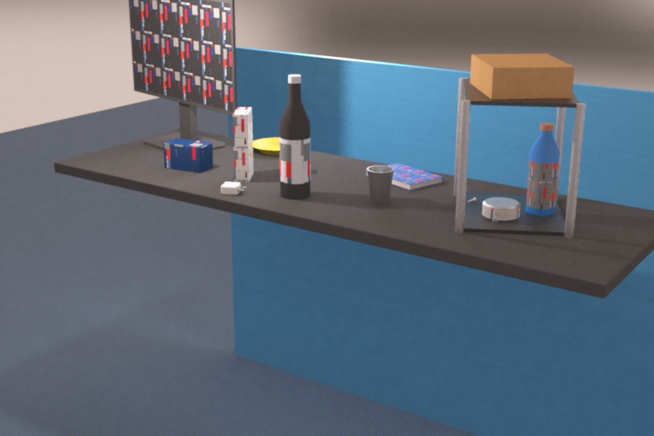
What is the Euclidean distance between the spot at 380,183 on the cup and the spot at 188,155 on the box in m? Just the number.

0.58

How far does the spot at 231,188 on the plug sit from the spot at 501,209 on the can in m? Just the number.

0.67

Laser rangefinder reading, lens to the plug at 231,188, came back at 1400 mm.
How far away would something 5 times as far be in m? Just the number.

7

